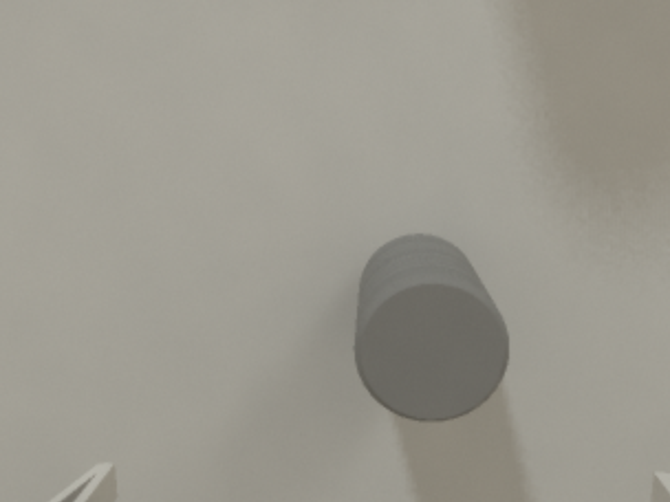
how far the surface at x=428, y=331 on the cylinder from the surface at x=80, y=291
8.9 centimeters
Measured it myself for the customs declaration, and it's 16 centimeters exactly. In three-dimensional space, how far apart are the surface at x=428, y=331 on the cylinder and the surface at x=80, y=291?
16 centimeters
